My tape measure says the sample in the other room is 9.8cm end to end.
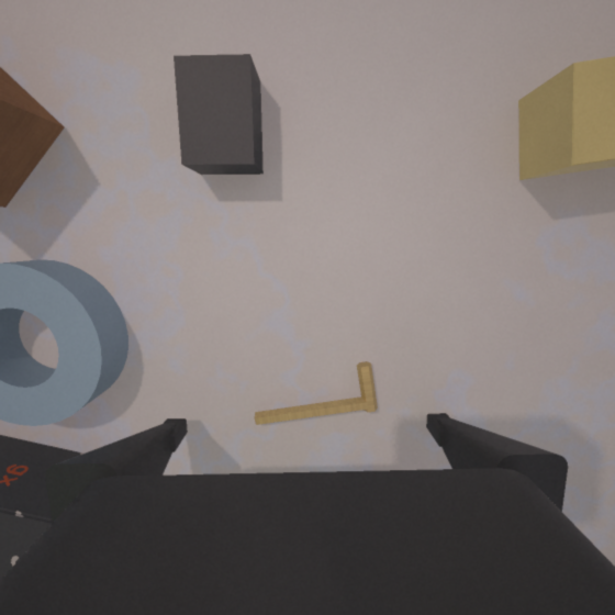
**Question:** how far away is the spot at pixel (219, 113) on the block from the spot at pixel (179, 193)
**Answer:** Approximately 3.7cm

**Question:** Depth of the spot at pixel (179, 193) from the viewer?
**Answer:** Approximately 13.5cm

